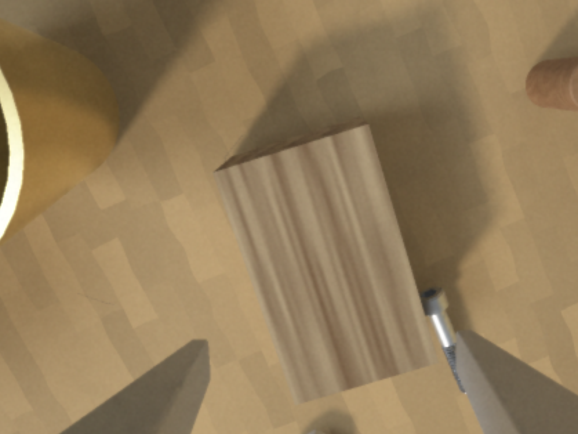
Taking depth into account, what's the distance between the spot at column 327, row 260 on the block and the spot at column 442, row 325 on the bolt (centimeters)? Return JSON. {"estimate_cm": 6.9}
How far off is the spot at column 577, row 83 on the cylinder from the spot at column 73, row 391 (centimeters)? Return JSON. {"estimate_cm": 23.8}
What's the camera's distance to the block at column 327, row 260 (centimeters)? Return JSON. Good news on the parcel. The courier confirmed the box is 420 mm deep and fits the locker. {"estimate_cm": 18.9}
